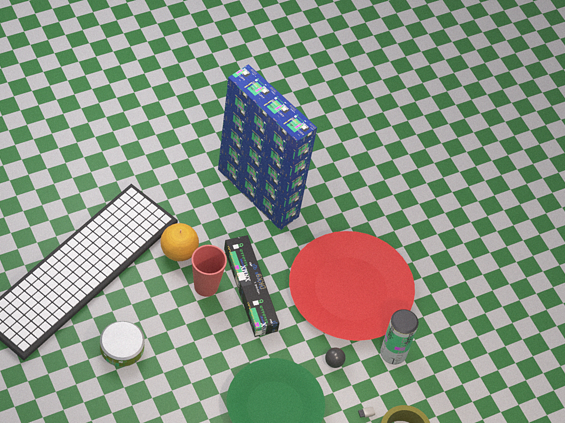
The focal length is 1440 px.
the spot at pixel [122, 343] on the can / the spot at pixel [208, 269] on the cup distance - 24 centimeters.
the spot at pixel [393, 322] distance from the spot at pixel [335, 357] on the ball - 14 centimeters.
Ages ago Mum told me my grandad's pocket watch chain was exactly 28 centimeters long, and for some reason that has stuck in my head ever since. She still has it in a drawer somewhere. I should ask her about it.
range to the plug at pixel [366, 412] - 275 centimeters.
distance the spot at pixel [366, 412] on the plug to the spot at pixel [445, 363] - 20 centimeters.
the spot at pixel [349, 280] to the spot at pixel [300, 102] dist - 46 centimeters.
